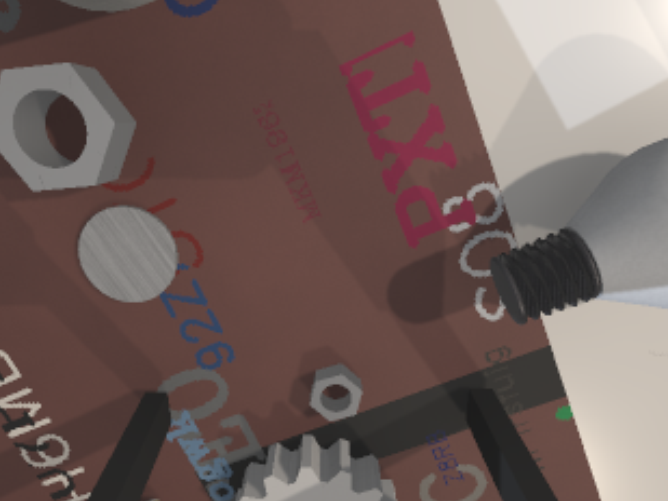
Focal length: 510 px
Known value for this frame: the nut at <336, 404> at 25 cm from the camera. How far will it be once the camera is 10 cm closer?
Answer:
15 cm.
